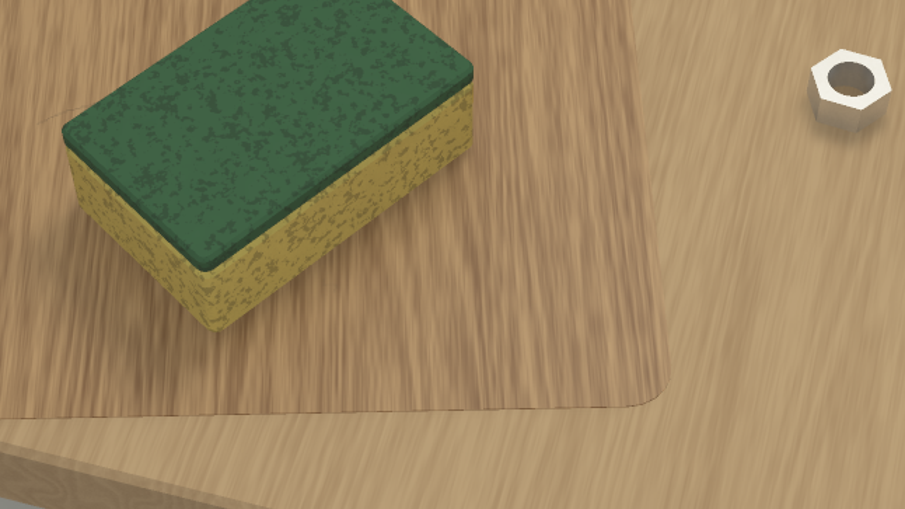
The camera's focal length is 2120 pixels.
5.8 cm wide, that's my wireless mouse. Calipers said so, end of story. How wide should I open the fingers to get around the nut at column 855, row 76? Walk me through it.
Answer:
Distance ≈ 57.7 cm
Edges: (808, 79), (889, 102)
Size in the image = √((889 − 808)² + (102 − 79)²) = 84 px
True size = distance × size in the image / focal length = 57.7 × 84 / 2120 = 2.3 cm
